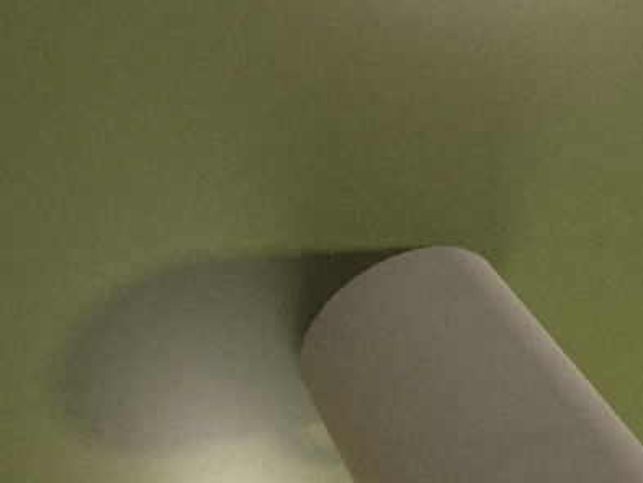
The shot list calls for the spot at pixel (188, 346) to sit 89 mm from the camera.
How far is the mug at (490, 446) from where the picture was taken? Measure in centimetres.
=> 24.3 cm.
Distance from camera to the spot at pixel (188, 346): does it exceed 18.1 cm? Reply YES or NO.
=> YES.
